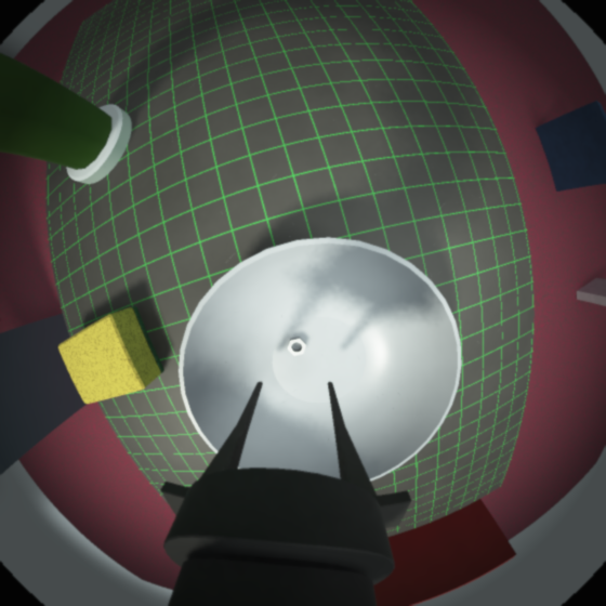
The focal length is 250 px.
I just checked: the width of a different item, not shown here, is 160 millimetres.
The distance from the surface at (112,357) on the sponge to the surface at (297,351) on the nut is 161 millimetres.
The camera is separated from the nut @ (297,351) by 196 millimetres.
